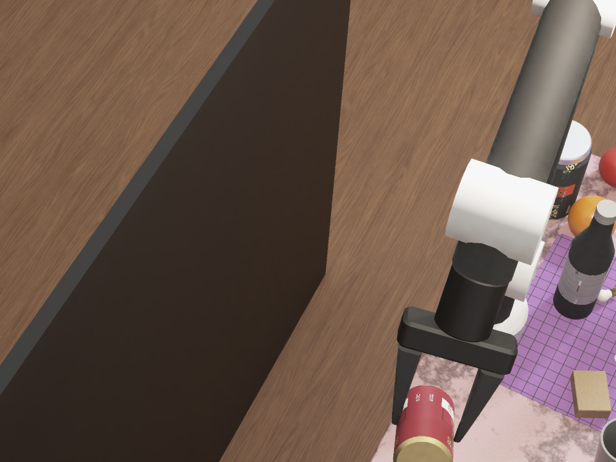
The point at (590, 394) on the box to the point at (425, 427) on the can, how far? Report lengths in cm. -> Around 46 centimetres
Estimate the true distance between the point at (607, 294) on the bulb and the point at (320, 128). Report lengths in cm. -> Around 58 centimetres
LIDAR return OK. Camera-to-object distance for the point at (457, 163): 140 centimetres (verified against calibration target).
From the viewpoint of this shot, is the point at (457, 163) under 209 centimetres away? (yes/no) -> Yes
